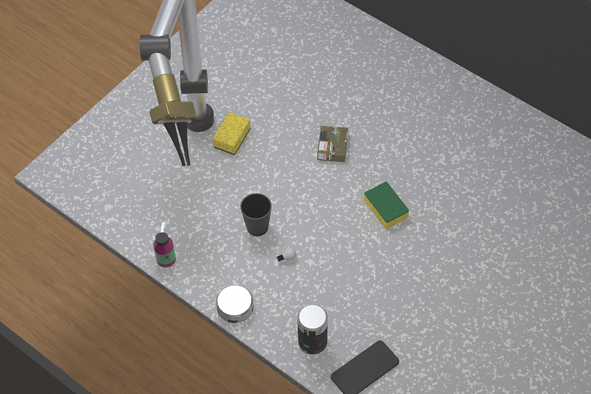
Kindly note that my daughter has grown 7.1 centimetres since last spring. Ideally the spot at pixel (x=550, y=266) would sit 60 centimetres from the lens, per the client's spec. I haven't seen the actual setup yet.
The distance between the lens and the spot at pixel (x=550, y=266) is 276 centimetres.
